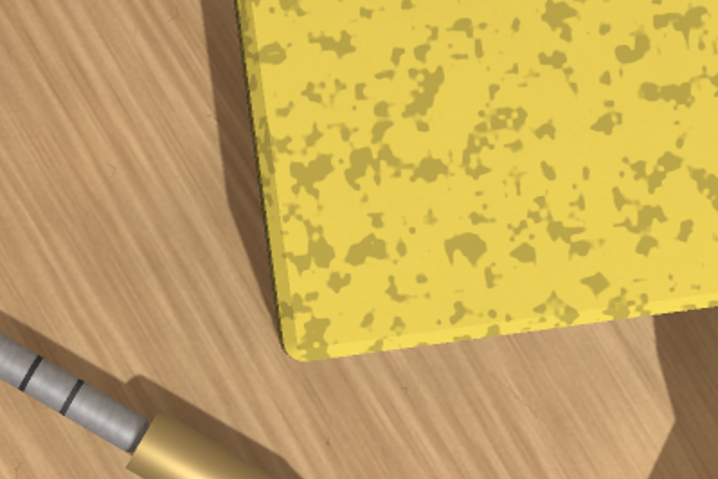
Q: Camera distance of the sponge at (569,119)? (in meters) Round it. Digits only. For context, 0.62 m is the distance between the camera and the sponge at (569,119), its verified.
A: 0.62
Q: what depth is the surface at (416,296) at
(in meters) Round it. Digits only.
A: 0.62
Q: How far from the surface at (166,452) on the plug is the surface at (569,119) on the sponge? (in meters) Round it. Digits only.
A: 0.11
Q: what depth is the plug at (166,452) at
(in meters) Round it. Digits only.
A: 0.64
